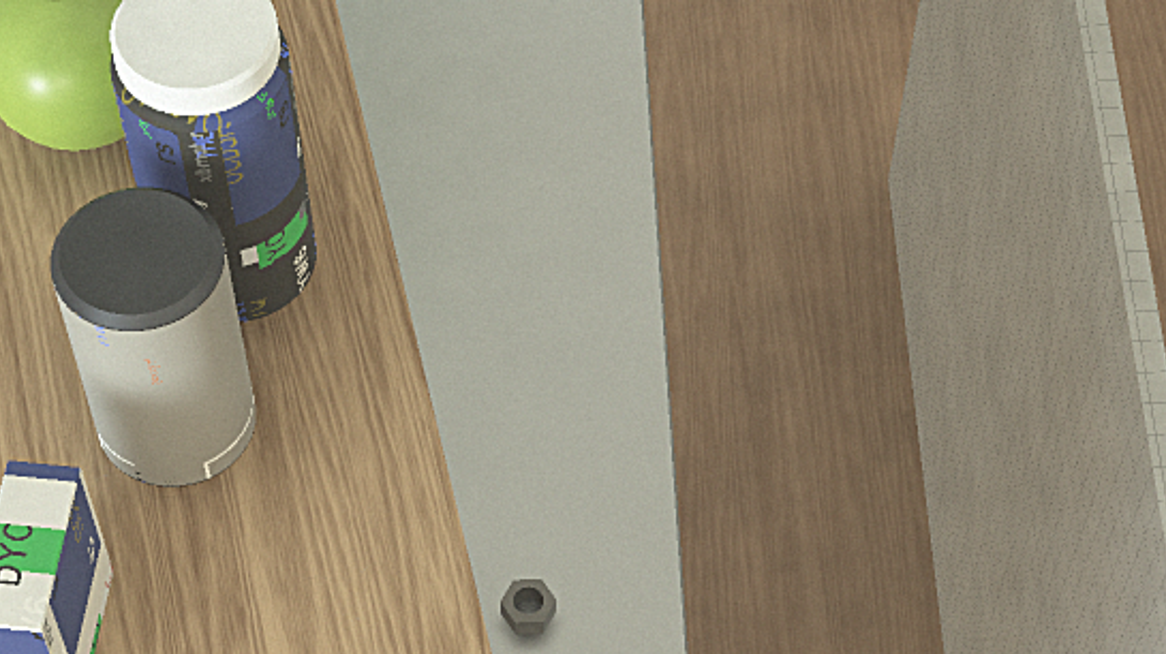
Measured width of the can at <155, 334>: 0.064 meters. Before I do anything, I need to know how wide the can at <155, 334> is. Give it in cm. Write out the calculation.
Actual span = 6.4 cm (as stated)
So the width is 6.4 cm.
